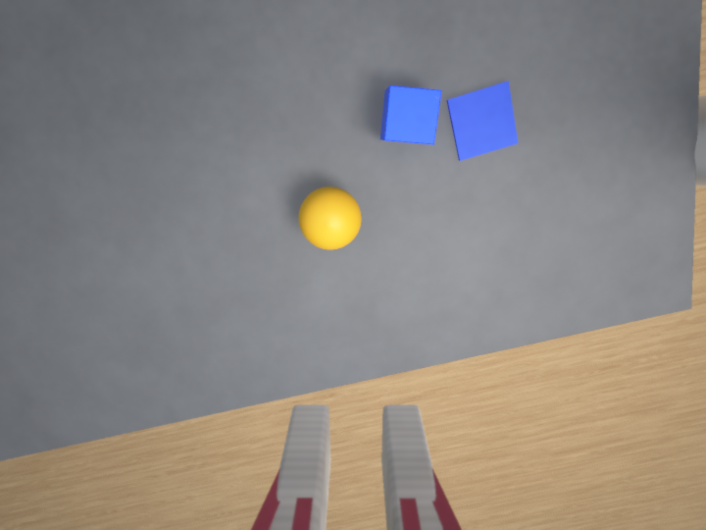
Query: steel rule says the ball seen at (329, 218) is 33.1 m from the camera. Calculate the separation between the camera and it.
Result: Roughly 33.1 cm. The 33.1 m figure must have the wrong number or unit.
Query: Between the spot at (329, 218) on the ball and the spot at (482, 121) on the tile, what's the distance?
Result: 16.7 cm
